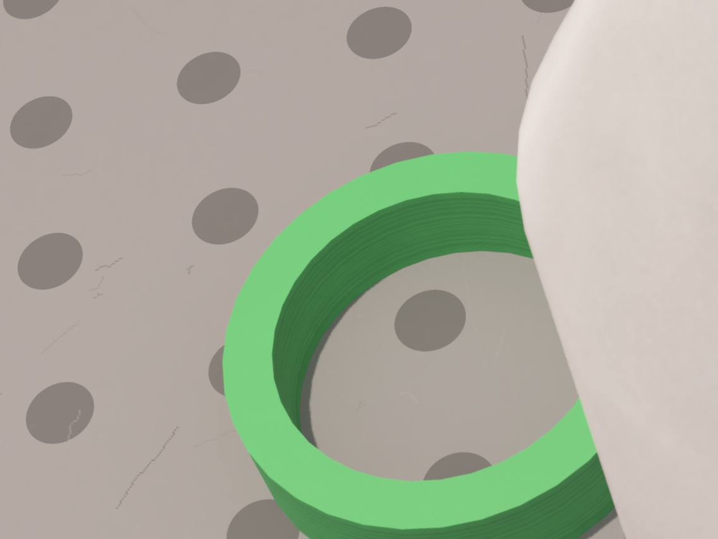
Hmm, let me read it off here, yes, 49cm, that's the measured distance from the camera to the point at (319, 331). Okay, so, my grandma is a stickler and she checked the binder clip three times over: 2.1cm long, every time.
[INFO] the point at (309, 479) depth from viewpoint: 44.9cm.
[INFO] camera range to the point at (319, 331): 49cm.
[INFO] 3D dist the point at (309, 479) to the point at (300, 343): 4.2cm.
